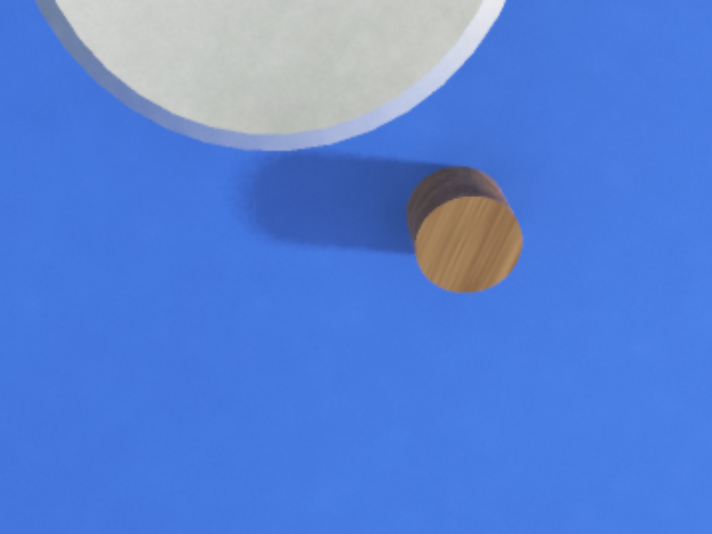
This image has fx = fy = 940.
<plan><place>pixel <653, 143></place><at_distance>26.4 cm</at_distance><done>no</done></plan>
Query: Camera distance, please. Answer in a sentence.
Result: The depth is 26.1 cm.
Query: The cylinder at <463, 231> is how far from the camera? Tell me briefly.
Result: About 24.5 cm.
